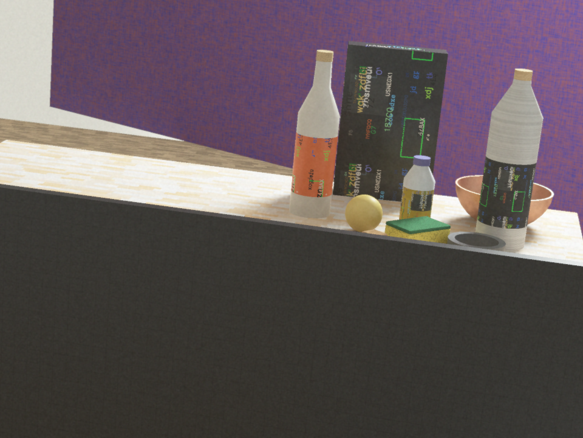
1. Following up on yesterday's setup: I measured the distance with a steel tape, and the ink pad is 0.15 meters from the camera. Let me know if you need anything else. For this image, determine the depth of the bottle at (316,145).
2.21 meters
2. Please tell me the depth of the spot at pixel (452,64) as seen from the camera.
5.94 meters
